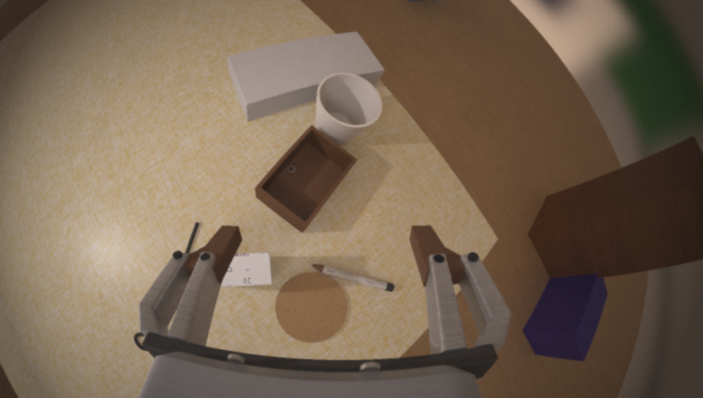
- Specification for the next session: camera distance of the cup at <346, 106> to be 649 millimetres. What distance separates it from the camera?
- About 366 millimetres.
